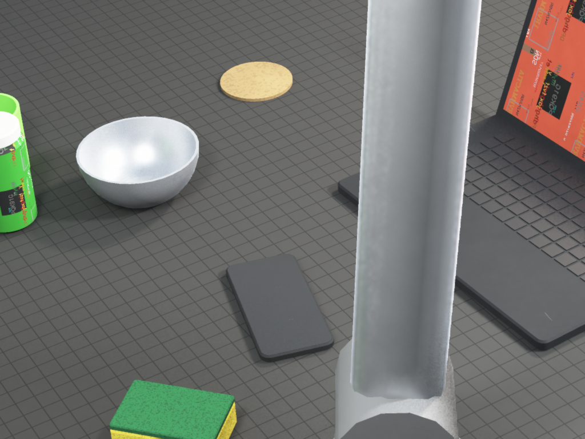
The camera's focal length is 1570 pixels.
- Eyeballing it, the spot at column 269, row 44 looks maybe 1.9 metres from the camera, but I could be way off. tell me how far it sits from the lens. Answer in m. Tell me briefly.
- 2 metres from the camera.
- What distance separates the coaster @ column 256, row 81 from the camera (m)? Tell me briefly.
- It's roughly 1.9 metres from the lens.
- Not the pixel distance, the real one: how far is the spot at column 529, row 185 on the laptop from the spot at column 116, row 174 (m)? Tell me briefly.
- Approximately 0.4 metres.
